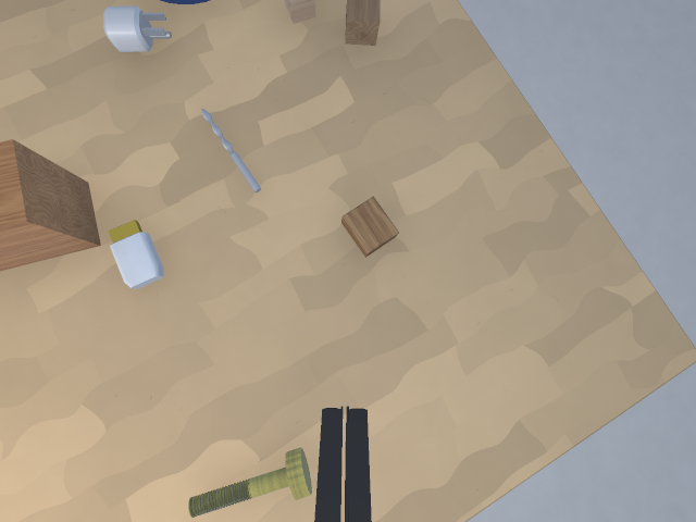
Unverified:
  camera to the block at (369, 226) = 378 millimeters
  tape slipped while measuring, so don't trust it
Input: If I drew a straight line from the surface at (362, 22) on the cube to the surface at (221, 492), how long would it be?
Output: 344 millimeters.
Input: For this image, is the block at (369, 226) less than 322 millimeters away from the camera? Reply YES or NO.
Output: YES.
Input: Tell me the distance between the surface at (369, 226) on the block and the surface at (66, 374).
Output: 235 millimeters.
